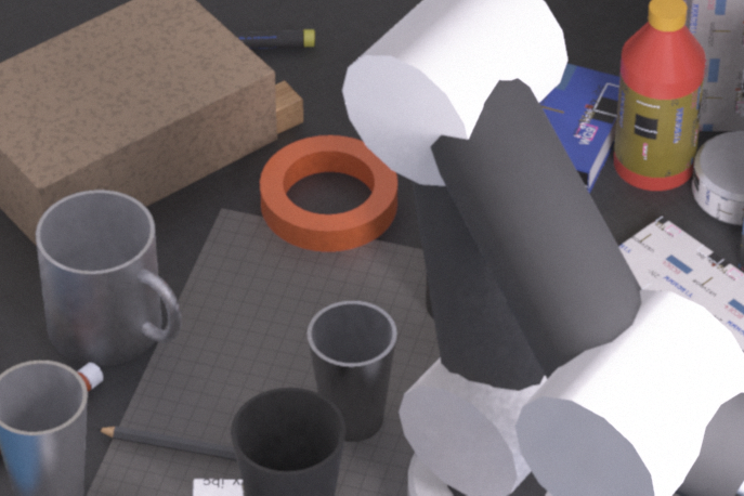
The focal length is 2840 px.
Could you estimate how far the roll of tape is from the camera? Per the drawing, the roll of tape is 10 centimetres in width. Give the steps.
Actual span = 10.0 cm (given)
Edge pixels: (261, 193), (396, 193)
Span in the image = 396 − 261 = 135 px
Distance from the camera = focal length × actual span / span in the image = 2840 × 10.0 / 135 = 210.4 cm
